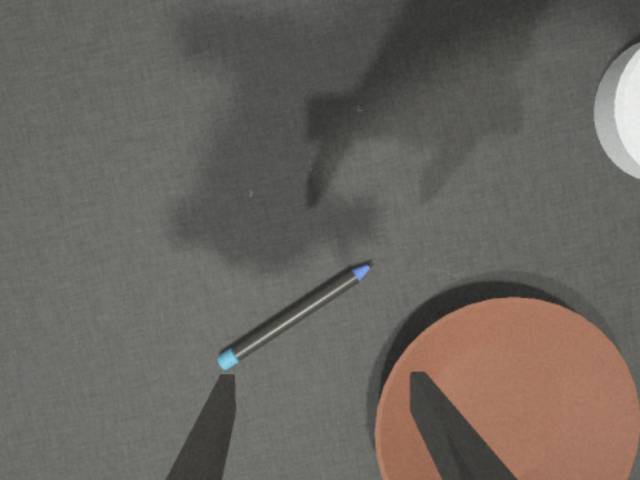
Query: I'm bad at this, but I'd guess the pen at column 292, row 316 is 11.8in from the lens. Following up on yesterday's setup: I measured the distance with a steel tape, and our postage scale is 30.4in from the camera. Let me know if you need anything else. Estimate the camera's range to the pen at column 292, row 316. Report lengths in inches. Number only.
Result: 11
